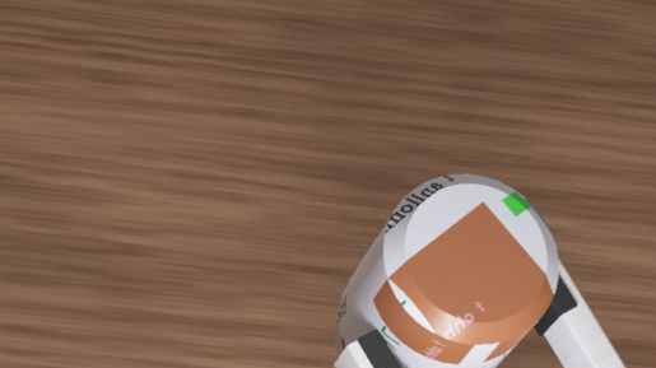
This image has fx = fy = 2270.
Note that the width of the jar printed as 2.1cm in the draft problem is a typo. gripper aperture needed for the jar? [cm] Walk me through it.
Distance from the camera ~ 77.5 cm
Edge pixels: (376, 239), (522, 337)
Span in the image = sqrt((522 - 376)**2 + (337 - 239)**2) = 176 px
Physical span = distance from the camera * span in the image / focal length = 77.5 * 176 / 2270 = 6.0 cm
